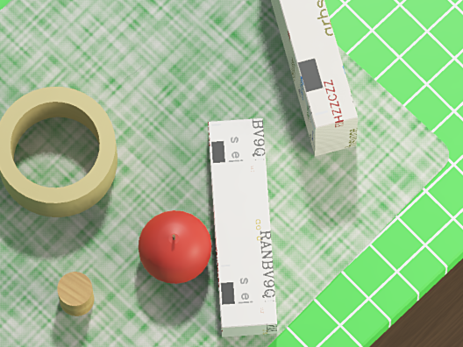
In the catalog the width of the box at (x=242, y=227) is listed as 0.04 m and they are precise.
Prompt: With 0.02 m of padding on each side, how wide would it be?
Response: That would be 0.08 m.

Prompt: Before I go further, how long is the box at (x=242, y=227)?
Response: 0.16 m end to end.

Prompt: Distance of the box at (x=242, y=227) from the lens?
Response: Depth: 3.23 m.

